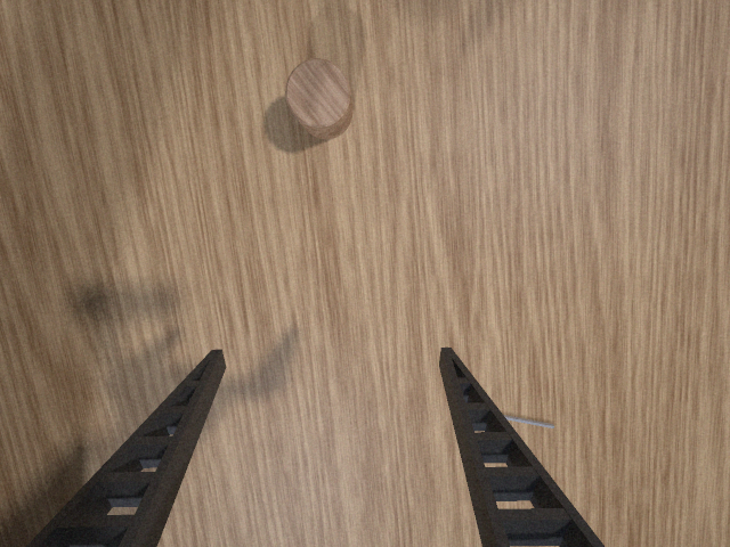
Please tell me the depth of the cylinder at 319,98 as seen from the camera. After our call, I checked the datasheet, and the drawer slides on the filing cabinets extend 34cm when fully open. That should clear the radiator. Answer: 23.3cm.
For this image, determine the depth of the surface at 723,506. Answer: 34cm.
